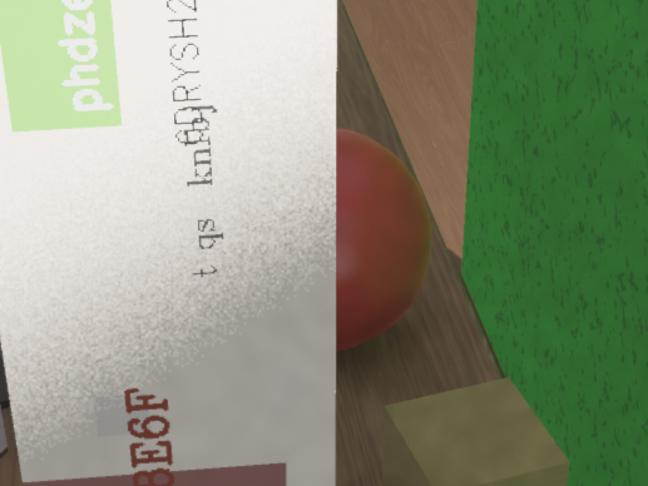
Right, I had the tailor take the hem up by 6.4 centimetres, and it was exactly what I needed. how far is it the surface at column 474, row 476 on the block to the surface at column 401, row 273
9.5 centimetres.
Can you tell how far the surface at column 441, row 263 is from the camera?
57.1 centimetres.
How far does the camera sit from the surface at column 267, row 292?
23.2 centimetres.
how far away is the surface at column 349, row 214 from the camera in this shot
48.3 centimetres.
